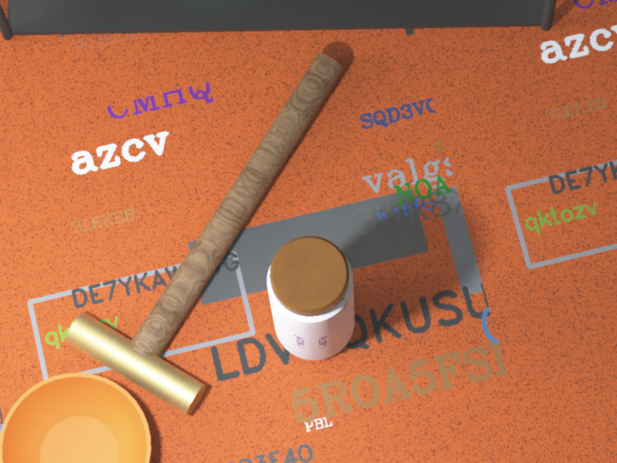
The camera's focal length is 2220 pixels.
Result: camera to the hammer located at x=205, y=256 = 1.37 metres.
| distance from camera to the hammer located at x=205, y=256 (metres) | 1.37 |
